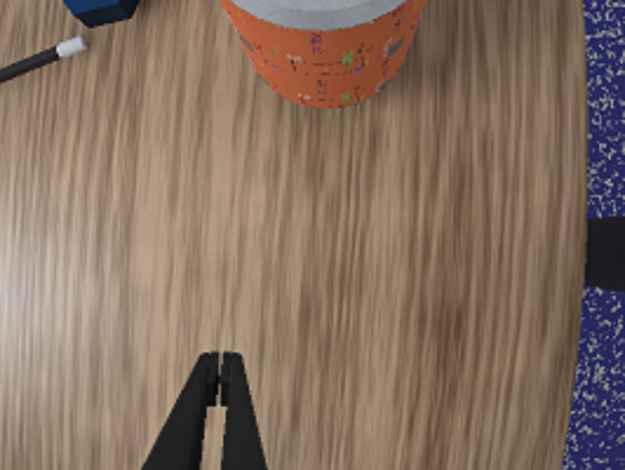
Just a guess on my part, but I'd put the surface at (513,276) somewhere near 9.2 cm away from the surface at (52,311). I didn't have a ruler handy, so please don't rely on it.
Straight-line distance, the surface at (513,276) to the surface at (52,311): 21 cm.
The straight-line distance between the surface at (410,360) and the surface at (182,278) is 10.6 cm.
